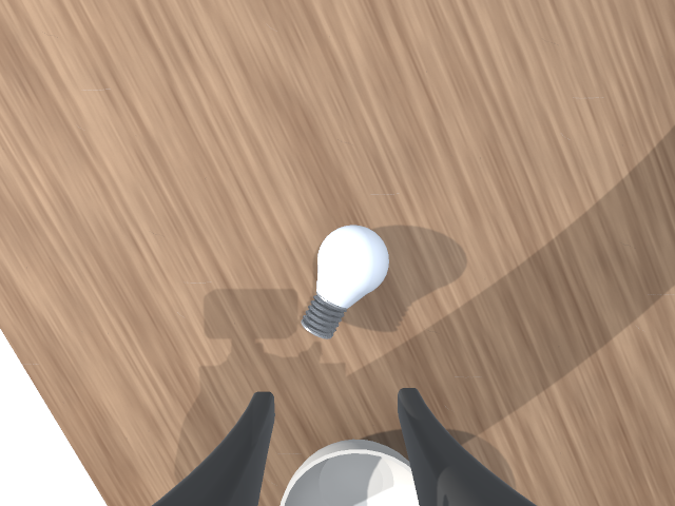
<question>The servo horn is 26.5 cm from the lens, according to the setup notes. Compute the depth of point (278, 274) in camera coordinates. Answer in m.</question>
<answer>0.312</answer>
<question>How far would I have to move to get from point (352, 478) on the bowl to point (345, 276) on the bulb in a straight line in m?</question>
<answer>0.18</answer>
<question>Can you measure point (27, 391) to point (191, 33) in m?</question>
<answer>1.31</answer>
